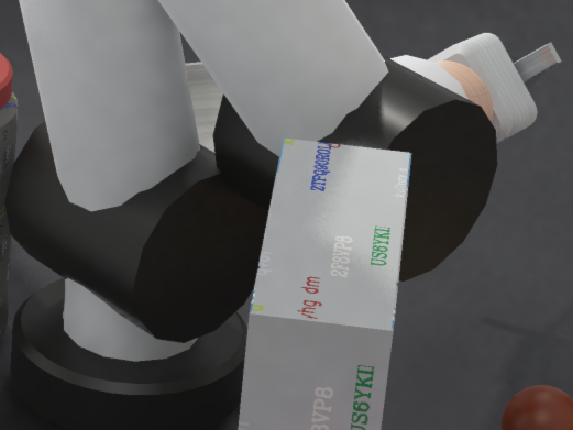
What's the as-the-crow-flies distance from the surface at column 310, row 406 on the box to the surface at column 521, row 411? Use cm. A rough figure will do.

28 cm

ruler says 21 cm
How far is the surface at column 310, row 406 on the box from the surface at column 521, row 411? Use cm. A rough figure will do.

21 cm

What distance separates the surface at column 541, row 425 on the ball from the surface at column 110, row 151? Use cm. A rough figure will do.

19 cm

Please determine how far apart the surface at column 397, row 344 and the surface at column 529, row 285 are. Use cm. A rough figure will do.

8 cm

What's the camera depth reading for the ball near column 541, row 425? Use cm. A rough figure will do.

103 cm

